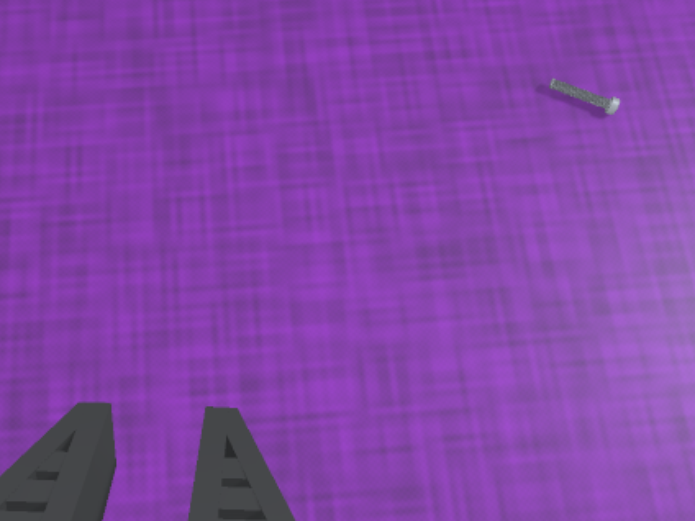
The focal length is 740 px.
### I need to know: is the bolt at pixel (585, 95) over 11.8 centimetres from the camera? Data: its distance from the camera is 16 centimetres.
Yes

